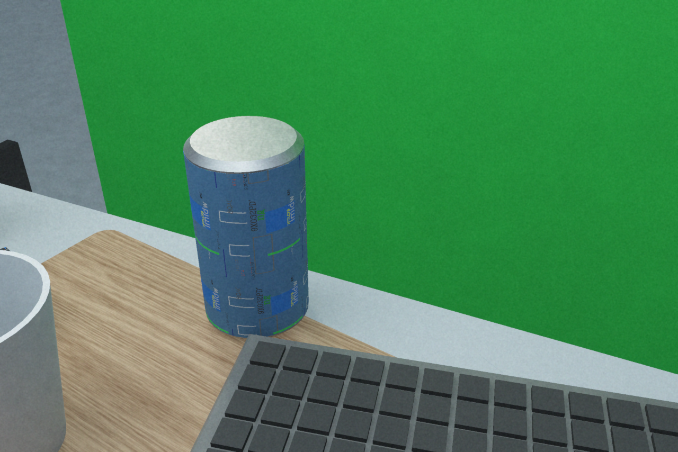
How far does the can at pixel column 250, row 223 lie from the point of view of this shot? 13.8in
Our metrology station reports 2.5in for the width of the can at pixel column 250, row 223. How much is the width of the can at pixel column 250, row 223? 2.5in
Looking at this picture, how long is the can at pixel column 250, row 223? 5.1in
